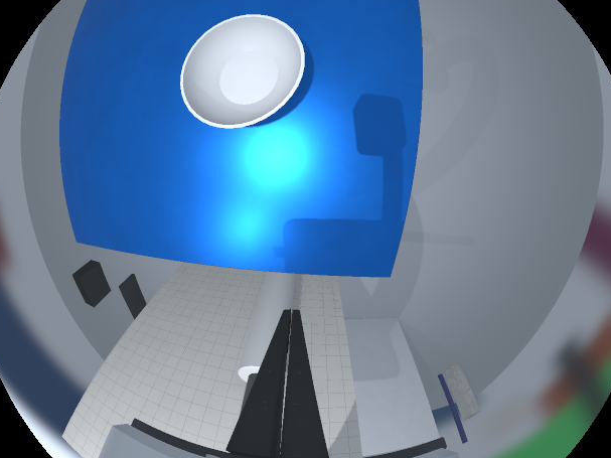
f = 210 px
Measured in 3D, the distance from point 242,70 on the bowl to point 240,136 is 70mm.
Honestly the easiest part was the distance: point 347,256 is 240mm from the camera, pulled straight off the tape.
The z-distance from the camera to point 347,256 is 240mm.
